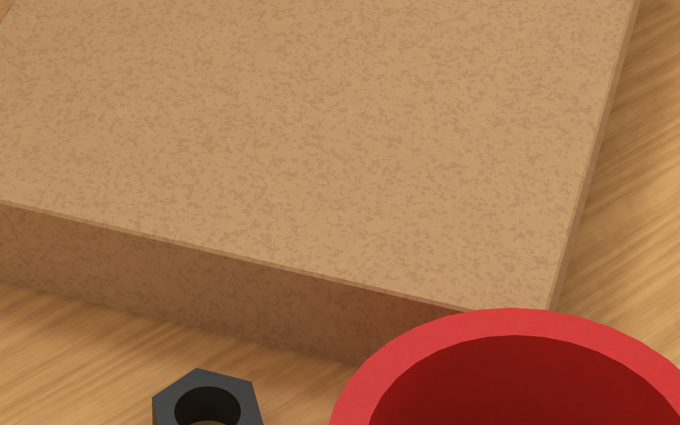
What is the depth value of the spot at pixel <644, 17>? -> 0.643 m
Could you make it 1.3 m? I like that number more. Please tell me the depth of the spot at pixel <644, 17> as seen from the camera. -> 0.643 m
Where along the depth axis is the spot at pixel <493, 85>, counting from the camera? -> 0.568 m
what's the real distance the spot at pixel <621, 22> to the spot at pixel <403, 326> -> 0.132 m
